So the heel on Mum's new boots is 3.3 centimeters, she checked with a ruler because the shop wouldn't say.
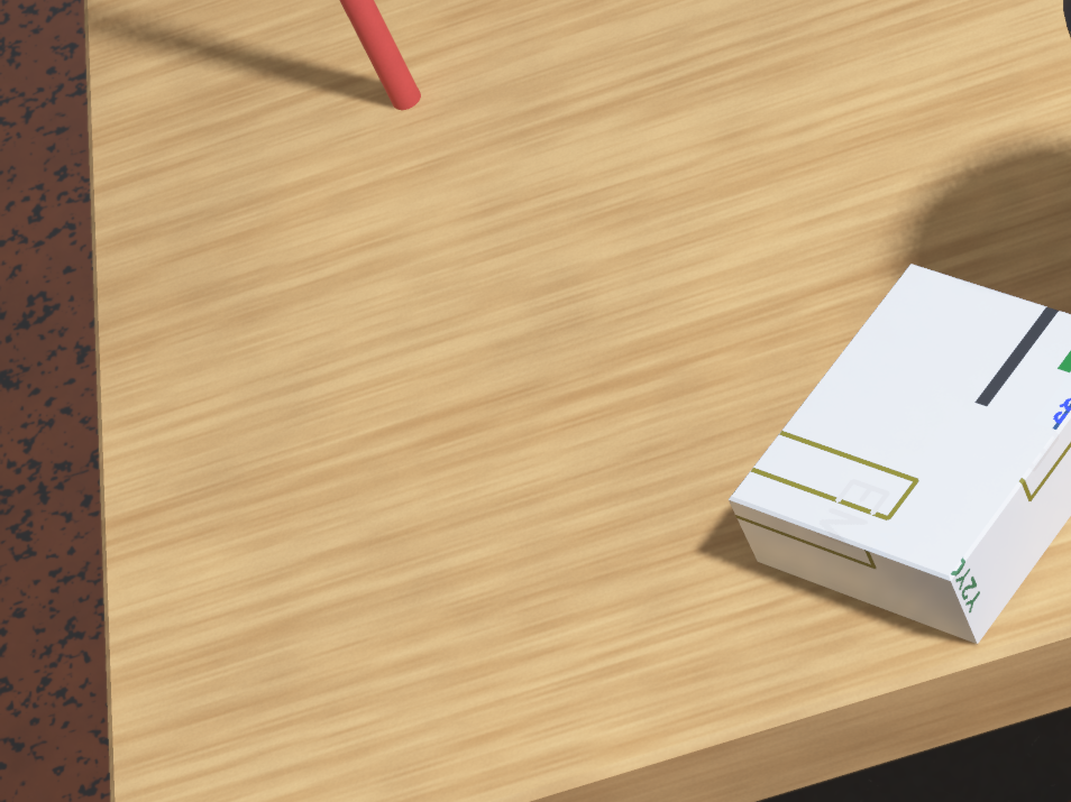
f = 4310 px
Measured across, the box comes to 7.4 centimeters.
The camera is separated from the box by 107.1 centimeters.
